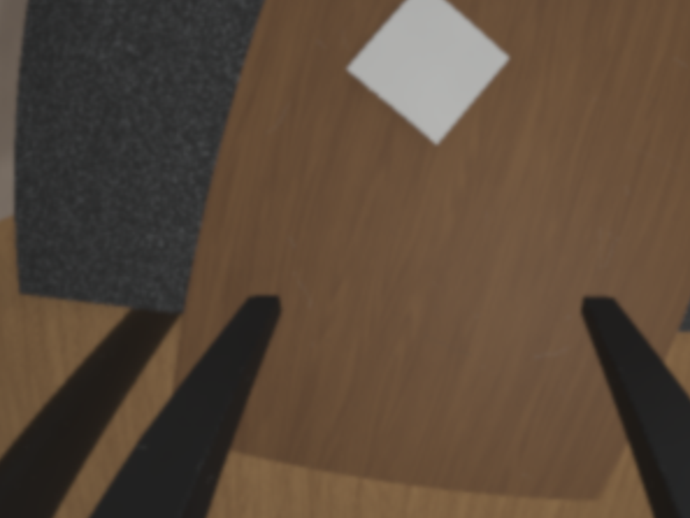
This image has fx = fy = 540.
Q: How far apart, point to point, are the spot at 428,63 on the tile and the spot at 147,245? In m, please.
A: 0.232 m
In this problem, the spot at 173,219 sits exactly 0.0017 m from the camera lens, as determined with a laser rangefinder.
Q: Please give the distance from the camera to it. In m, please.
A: About 0.366 m, going by the photo. Is 0.0017 m a typo?
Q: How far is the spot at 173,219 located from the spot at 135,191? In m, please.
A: 0.034 m
